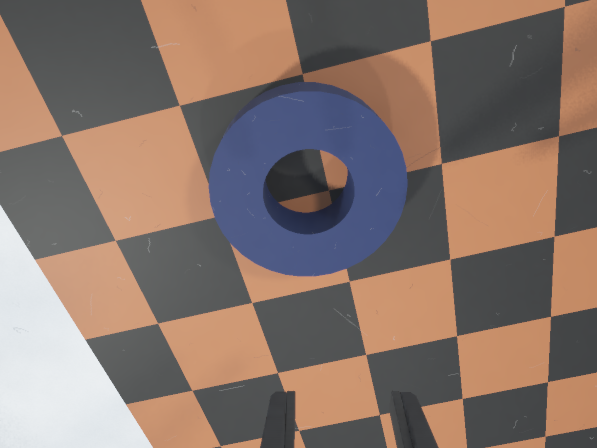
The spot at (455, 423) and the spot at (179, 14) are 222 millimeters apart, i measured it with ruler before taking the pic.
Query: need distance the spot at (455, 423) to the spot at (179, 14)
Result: 222 millimeters
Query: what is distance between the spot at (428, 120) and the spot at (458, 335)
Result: 101 millimeters
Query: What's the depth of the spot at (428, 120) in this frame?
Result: 147 millimeters
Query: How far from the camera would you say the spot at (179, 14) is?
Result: 130 millimeters
